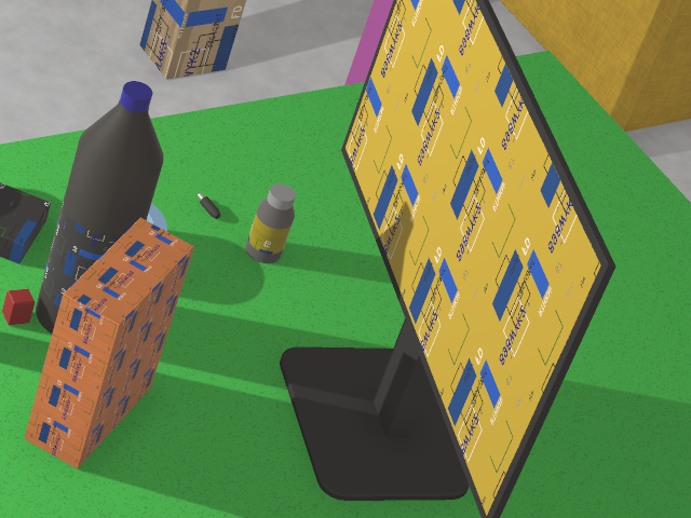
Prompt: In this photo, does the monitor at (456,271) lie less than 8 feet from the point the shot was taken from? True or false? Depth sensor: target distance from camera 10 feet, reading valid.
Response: false

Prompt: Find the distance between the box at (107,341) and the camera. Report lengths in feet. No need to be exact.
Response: 10 feet

